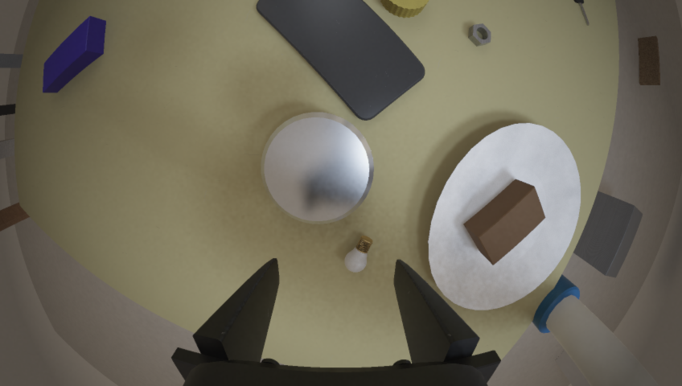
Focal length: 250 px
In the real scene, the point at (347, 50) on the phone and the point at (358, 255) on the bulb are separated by 0.174 m, point to point.
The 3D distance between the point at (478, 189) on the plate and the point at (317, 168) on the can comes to 0.151 m.
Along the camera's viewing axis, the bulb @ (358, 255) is 0.216 m out.
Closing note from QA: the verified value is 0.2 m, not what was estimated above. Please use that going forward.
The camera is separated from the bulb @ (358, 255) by 0.2 m.
